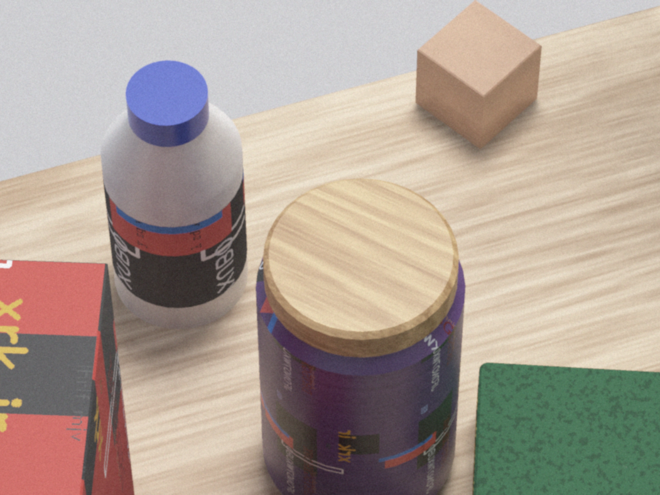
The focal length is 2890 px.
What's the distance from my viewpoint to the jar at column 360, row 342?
97.4 centimetres from the camera.

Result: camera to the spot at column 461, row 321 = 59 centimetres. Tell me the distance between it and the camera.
It's 59 centimetres away.

